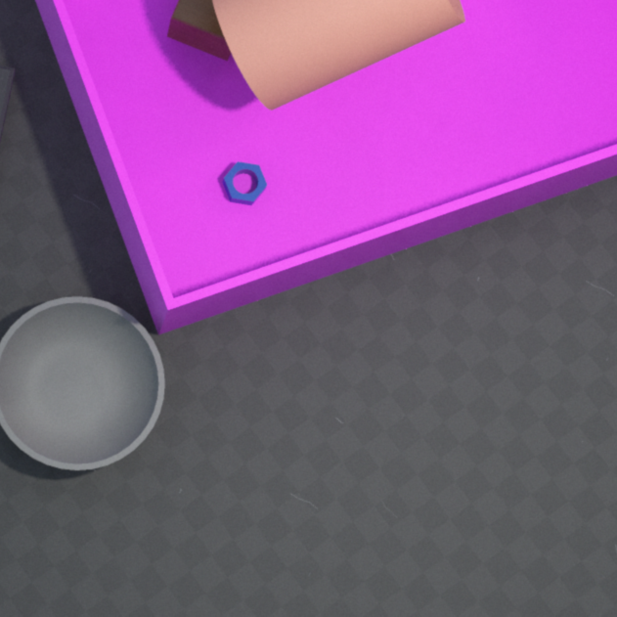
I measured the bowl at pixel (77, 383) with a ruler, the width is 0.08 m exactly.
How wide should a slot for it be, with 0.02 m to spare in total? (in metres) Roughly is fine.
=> 0.1
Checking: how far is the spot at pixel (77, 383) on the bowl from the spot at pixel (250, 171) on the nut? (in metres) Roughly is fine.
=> 0.13
